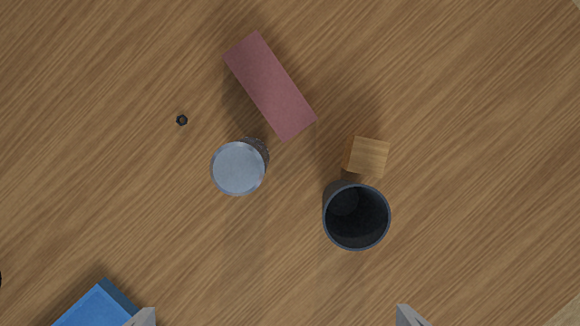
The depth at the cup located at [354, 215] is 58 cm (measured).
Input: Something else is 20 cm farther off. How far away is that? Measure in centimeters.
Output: 78 cm.
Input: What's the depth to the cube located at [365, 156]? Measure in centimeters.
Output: About 53.3 cm.
